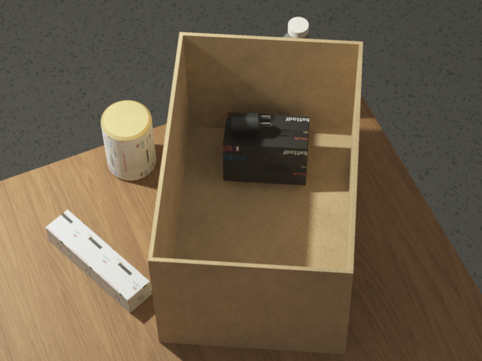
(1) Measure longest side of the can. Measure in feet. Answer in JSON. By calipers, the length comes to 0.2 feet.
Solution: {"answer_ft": 0.2}
